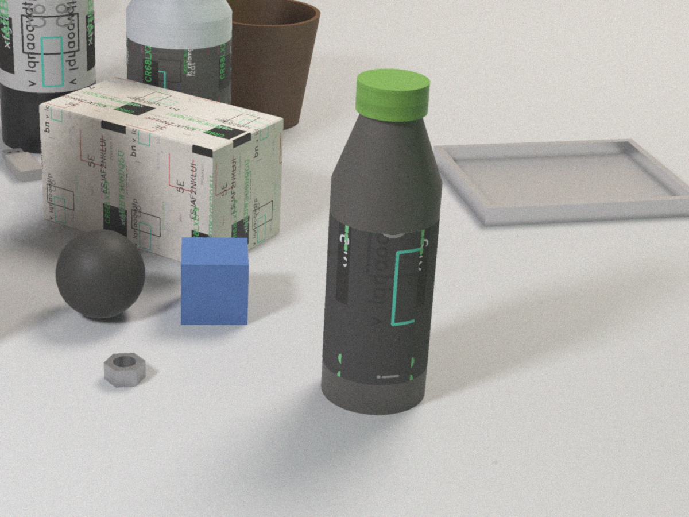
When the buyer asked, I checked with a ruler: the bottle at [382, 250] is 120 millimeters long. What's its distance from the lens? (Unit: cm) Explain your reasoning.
Real size: about 12.0 cm, as given
Endpoints: (369, 414), (395, 69)
Apparent size = sqrt((395 - 369)^2 + (414 - 69)^2) = 346 px
Focal length: about 1410 px
Depth = focal length * real size / apparent size = 1410 * 12.0 / 346 = 48.9 cm
